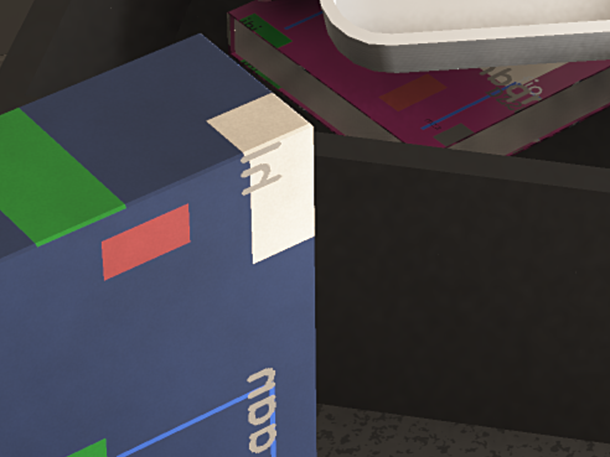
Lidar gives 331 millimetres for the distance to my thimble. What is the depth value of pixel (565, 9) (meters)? 1.204 metres
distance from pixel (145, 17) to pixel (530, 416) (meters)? 0.265 metres
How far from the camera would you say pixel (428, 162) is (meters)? 1.081 metres
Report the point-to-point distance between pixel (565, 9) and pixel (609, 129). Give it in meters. 0.101 metres
